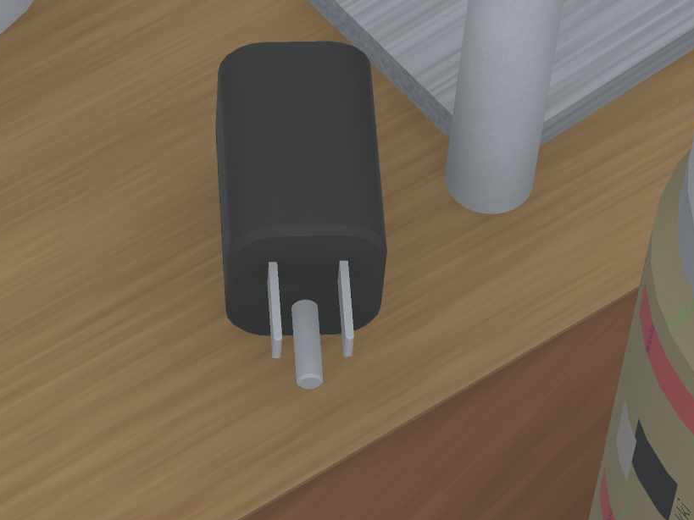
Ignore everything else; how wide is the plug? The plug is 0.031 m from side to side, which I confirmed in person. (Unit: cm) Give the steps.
True size = 3.1 cm (your figure)
Answer: 3.1 cm
